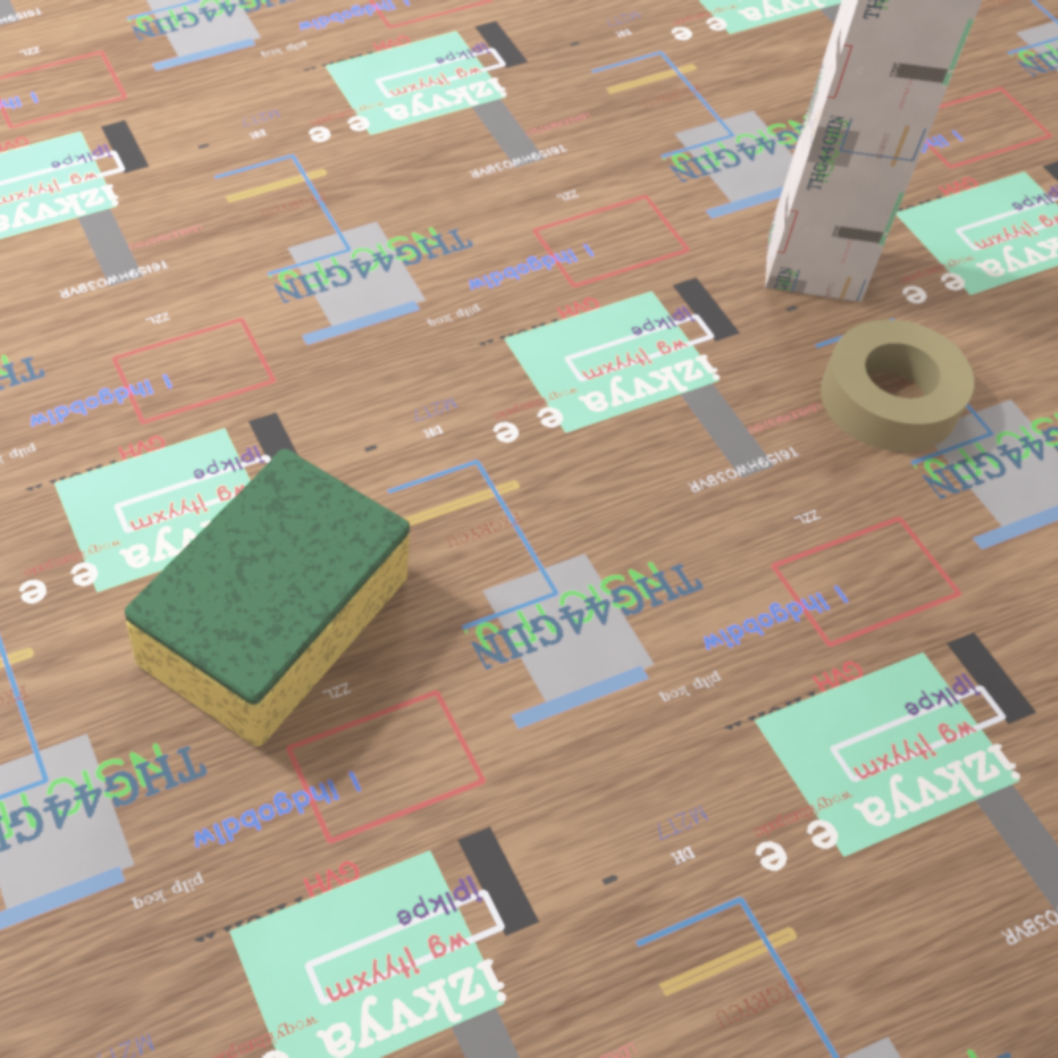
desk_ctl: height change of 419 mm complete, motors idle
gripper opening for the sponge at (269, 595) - 71 mm.
